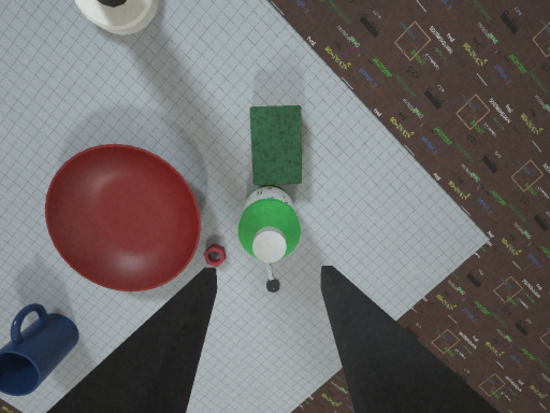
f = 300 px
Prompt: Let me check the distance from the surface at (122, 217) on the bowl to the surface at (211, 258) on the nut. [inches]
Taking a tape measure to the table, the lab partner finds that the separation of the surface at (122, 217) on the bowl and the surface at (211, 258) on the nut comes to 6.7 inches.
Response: 6.7 inches

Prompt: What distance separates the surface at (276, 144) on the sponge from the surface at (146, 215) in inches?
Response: 10.4 inches

